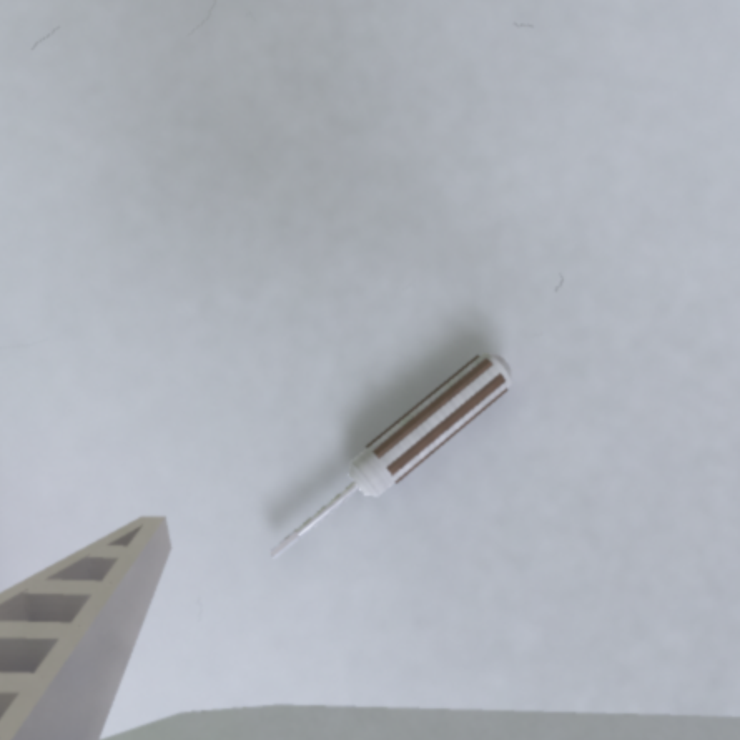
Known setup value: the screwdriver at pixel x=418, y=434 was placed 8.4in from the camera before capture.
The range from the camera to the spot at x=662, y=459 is 8.8in.
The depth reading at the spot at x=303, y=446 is 9in.
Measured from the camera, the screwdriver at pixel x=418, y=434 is 8.4in away.
